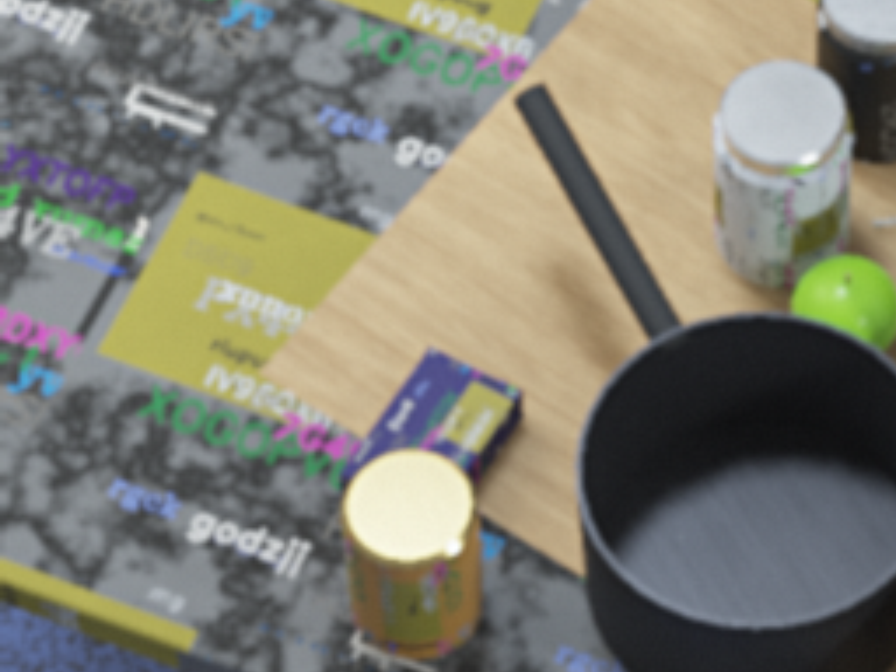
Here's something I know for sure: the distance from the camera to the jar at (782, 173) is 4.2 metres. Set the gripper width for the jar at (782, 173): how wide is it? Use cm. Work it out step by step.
Distance from the camera = 420.0 cm (given)
Edge pixels: (715, 173), (848, 173)
Size in pixels = 848 − 715 = 133 px
Focal length ≈ 6550 px
Physical size = distance from the camera × size in pixels ÷ focal length = 420.0 × 133 ÷ 6550 = 8.5 cm
